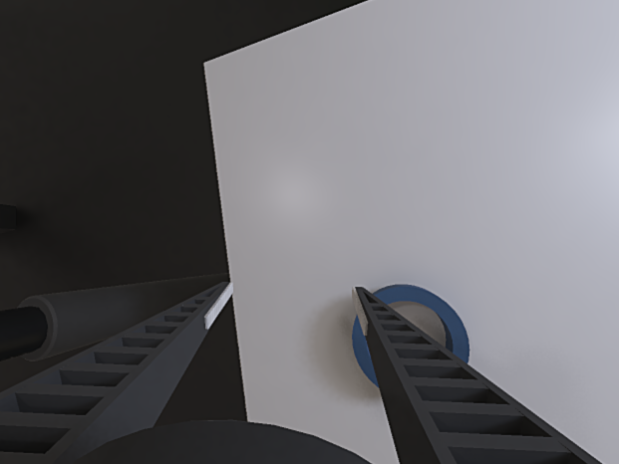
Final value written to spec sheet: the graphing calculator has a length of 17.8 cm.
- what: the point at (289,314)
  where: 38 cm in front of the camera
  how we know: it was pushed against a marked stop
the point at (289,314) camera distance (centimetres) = 38
